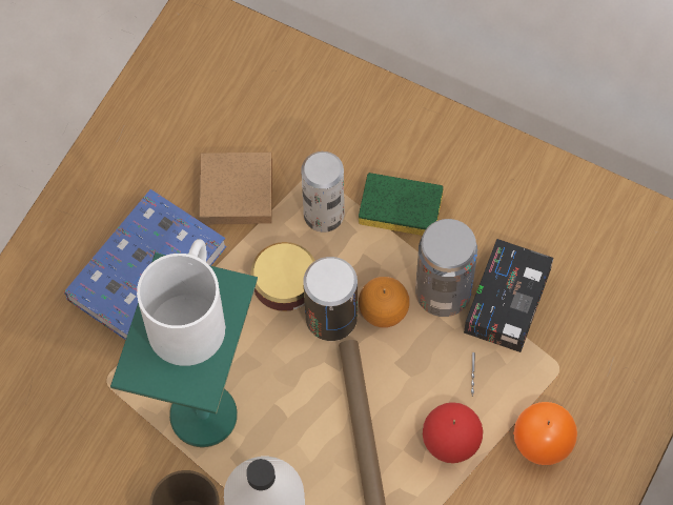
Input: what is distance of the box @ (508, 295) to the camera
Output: about 2.3 m
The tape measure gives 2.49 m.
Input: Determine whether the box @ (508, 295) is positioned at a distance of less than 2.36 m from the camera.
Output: no
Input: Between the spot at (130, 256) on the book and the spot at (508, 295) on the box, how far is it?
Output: about 0.52 m
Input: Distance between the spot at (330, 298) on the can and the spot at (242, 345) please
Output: about 0.18 m
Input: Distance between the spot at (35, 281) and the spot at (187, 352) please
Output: about 0.49 m
